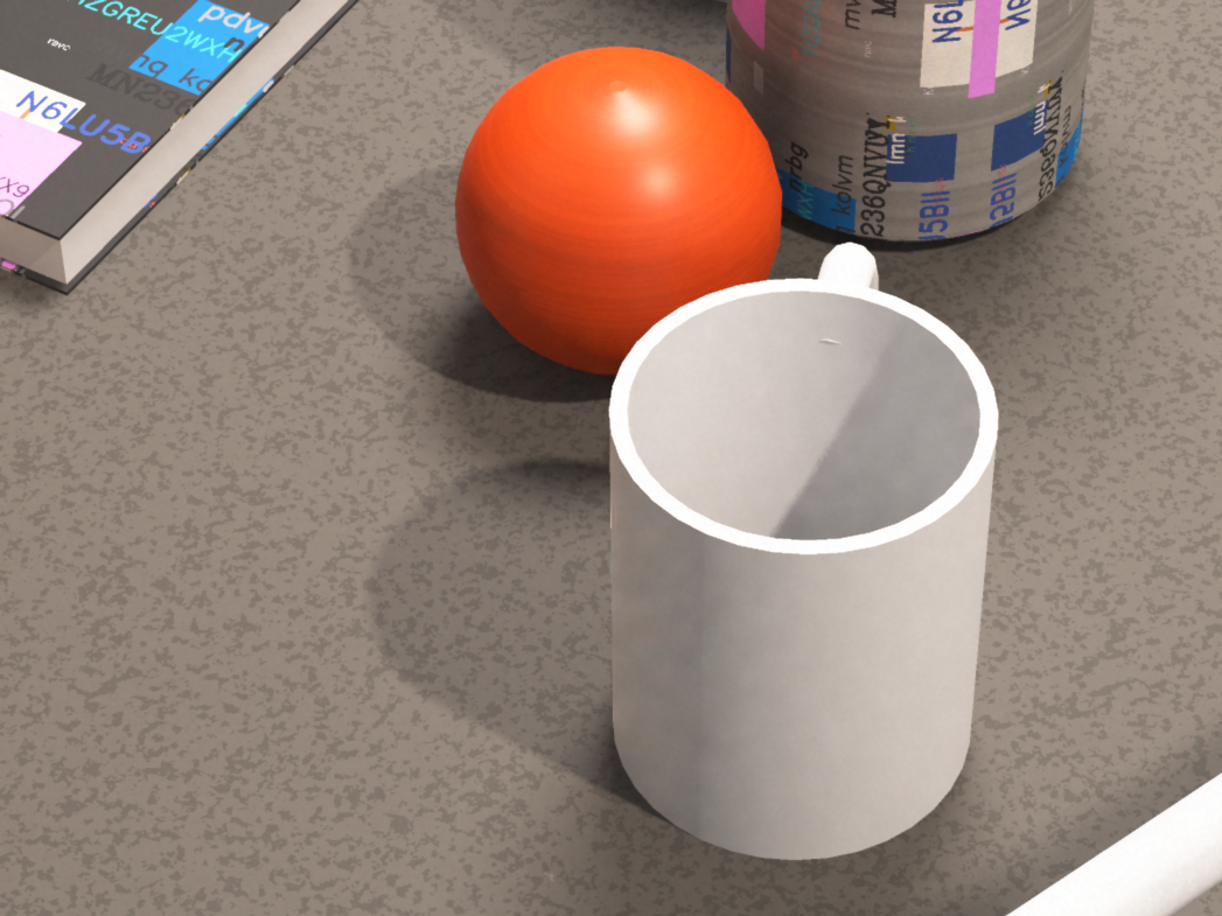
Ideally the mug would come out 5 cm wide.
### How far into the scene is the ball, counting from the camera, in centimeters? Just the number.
77.9

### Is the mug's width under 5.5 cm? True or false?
False.

